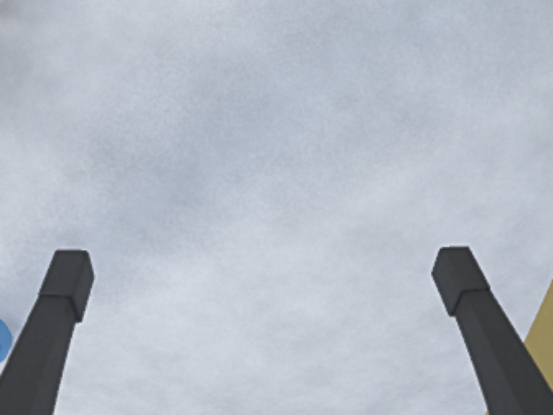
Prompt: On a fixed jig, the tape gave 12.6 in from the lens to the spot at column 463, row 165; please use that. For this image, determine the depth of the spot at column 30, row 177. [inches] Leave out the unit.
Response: 12.1

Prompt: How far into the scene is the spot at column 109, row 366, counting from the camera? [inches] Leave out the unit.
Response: 17.1

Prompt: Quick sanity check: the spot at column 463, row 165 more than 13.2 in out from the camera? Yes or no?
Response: No

